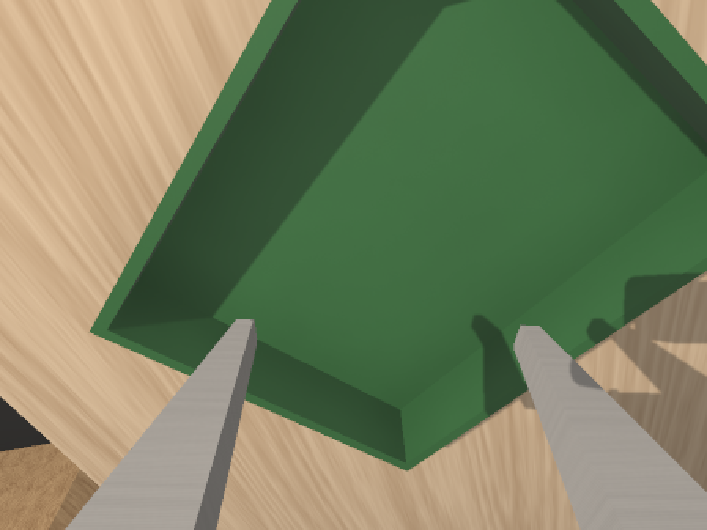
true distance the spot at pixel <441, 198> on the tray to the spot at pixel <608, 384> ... 6.7 inches
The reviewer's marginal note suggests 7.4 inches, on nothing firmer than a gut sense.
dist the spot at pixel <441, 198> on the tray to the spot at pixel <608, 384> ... 6.7 inches
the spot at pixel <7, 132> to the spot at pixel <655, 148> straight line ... 10.4 inches
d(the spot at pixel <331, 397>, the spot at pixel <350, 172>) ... 5.1 inches
